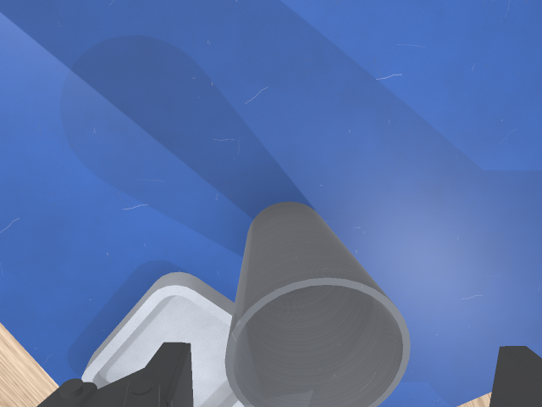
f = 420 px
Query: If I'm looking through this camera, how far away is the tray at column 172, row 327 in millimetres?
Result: approximately 284 millimeters
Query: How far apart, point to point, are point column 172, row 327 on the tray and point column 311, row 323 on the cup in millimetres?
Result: approximately 105 millimeters
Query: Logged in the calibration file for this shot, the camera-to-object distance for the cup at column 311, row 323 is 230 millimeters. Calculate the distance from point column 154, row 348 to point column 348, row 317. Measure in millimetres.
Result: approximately 146 millimeters
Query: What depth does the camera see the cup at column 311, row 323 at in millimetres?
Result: 230 millimeters
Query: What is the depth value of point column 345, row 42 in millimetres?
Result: approximately 230 millimeters
